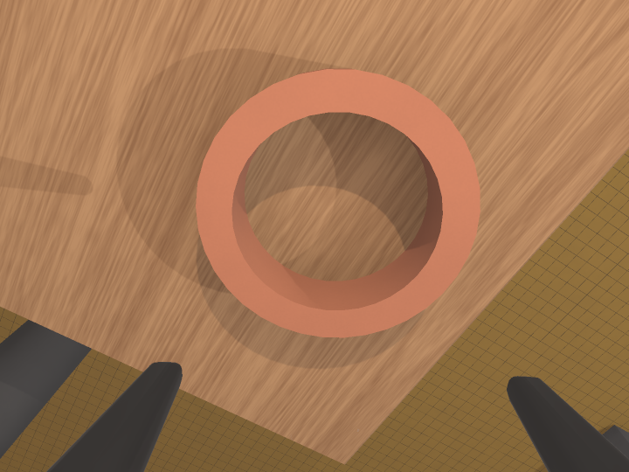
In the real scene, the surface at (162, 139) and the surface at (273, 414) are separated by 14.8 cm, point to point.
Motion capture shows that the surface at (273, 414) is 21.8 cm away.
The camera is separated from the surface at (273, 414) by 21.8 cm.
